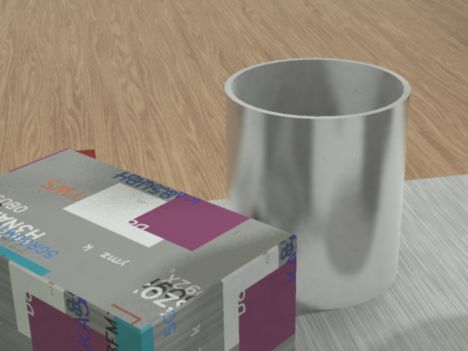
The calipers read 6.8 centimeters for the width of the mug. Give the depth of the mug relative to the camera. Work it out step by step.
True size = 6.8 cm, as given
Edges: (227, 183), (403, 183)
Apparent size = 403 − 227 = 176 px
Focal length ≈ 860 px
Distance = focal length × true size ÷ apparent size = 860 × 6.8 ÷ 176 = 33.2 cm
